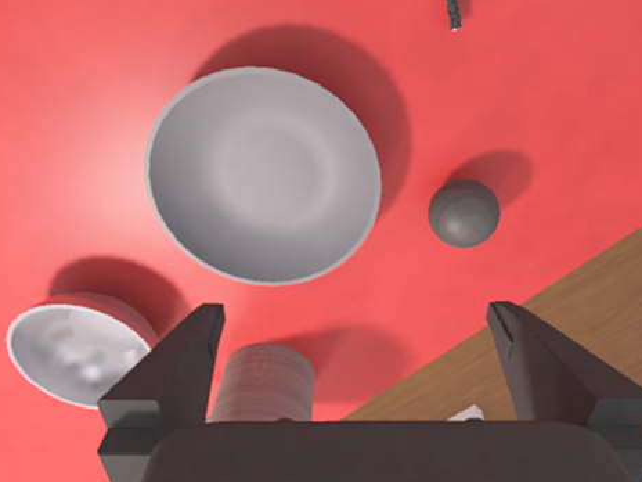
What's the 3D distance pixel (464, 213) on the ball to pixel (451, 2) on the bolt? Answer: 102 mm.
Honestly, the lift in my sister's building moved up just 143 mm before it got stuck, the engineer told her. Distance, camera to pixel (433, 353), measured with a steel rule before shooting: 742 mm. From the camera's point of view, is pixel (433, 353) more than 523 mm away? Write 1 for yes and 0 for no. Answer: 1
